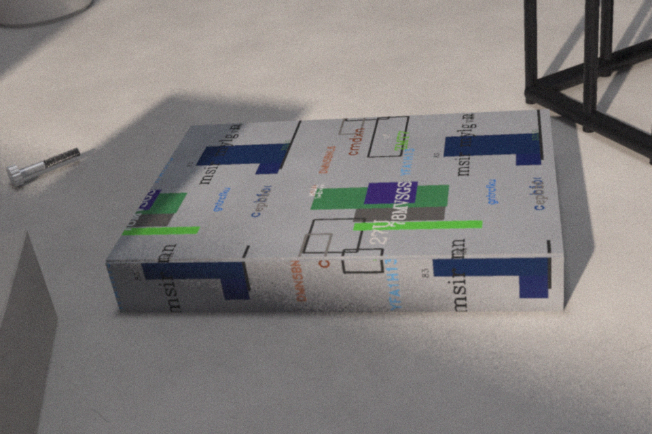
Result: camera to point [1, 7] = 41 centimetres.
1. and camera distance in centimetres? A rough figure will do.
41 centimetres
